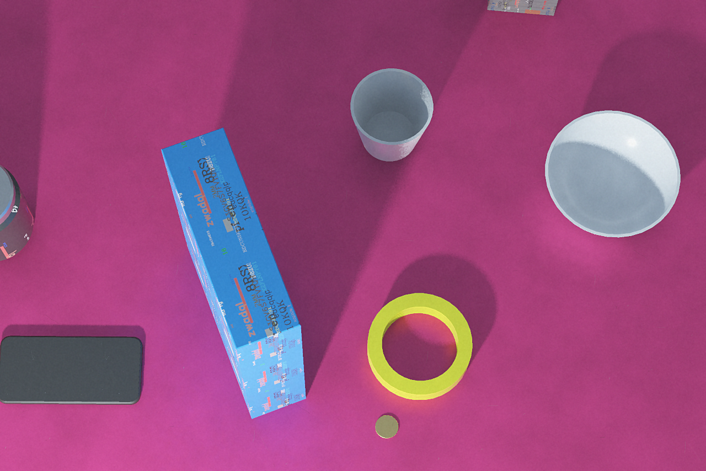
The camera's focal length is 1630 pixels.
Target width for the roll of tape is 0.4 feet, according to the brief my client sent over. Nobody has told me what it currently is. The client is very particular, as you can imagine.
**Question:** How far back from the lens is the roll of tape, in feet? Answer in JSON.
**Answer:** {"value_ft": 5.4}

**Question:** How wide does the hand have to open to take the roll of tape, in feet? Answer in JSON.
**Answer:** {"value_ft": 0.3}

